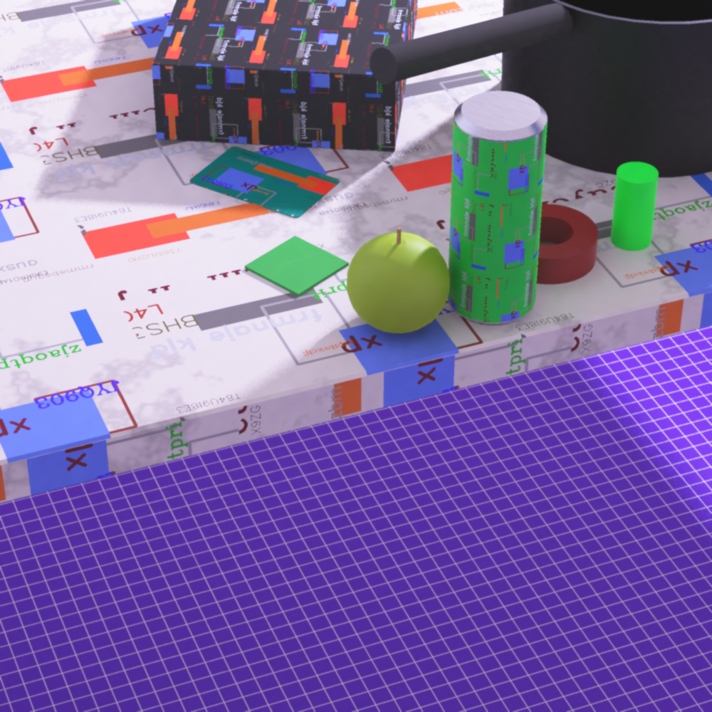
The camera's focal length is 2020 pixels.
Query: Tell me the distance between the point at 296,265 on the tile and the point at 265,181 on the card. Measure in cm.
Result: The straight-line distance between the point at 296,265 on the tile and the point at 265,181 on the card is 10.3 centimeters.
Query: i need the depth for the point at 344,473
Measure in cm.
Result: The depth at the point at 344,473 is 228.8 centimeters.
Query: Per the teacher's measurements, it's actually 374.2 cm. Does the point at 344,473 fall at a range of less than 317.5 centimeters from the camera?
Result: no
